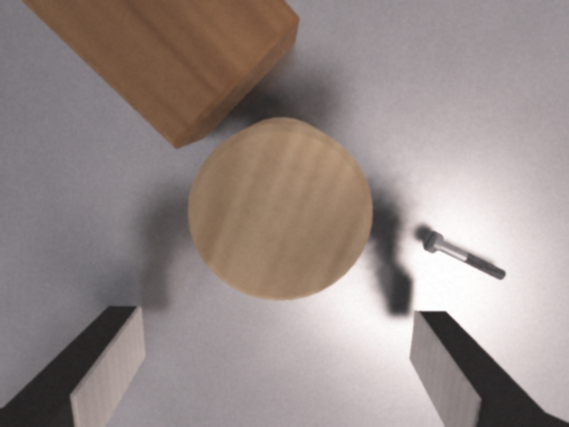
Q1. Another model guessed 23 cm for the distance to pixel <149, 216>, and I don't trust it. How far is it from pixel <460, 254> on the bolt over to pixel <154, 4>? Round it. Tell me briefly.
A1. roughly 8 cm

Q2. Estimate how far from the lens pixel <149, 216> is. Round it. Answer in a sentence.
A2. It's about 9 cm away.

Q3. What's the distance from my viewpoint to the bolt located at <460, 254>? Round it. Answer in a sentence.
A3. The bolt located at <460, 254> sits about 9 cm away.

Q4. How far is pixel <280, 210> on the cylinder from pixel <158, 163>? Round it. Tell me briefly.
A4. Approximately 5 cm.

